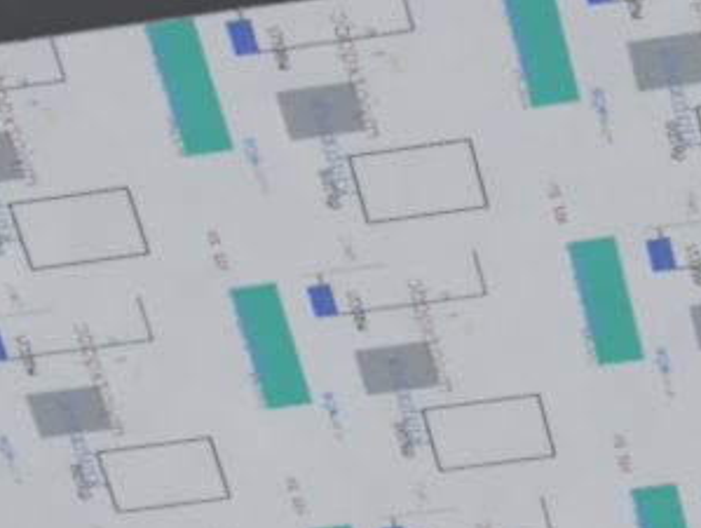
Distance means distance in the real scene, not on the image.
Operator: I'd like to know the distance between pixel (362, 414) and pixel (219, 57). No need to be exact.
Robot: 8 cm
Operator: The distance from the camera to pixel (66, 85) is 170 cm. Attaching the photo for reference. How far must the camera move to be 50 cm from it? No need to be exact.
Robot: 120 cm
